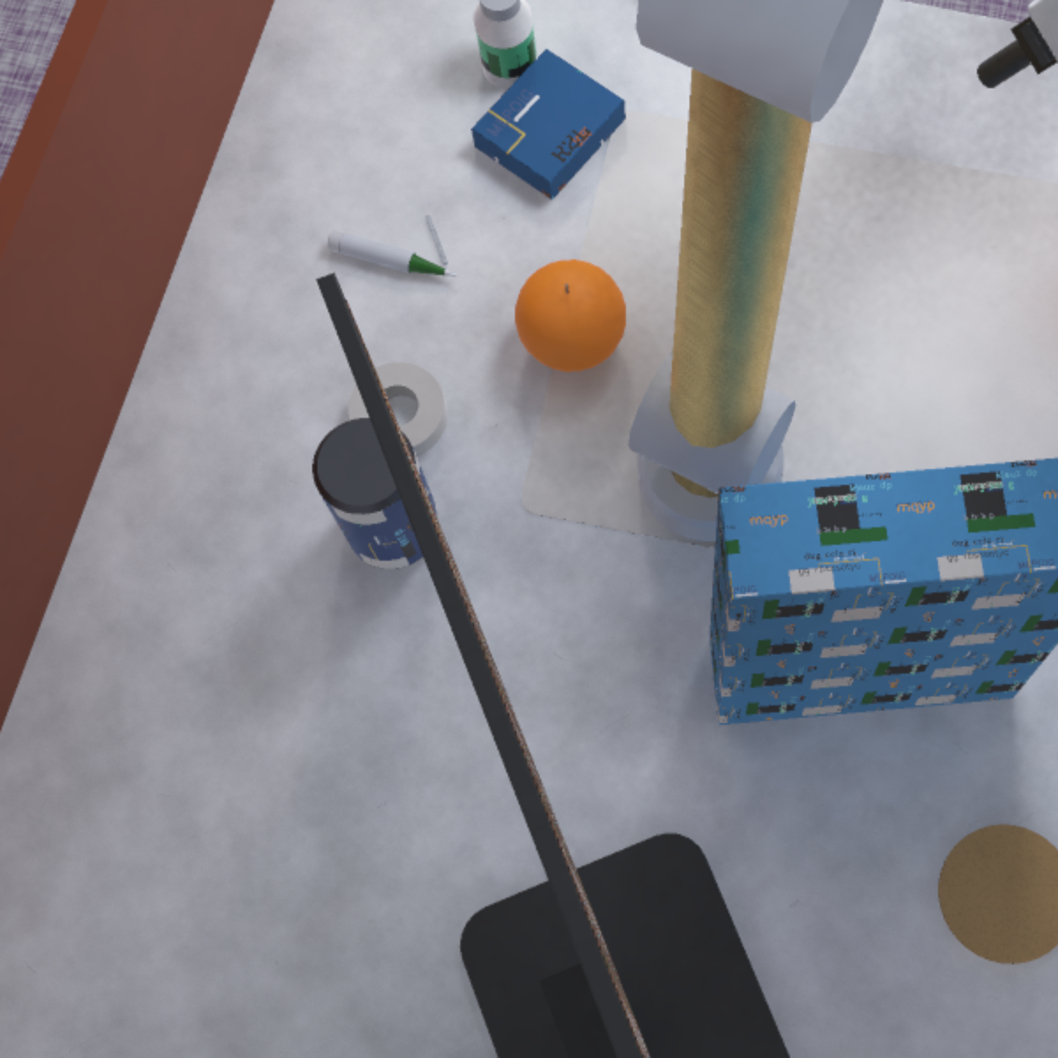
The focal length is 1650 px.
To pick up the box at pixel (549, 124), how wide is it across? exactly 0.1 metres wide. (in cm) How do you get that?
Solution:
Physical size = 10.0 cm (as stated)
Answer: 10.0 cm
